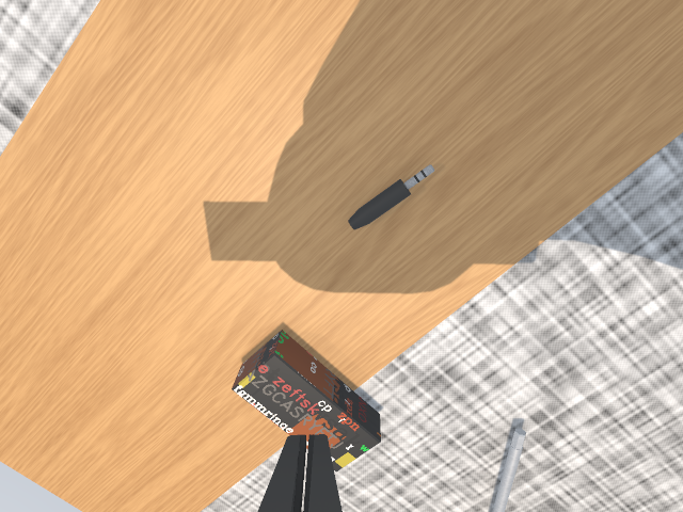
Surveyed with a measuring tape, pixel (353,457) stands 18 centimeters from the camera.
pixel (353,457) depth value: 18 centimeters
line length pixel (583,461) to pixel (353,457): 10.3 centimeters
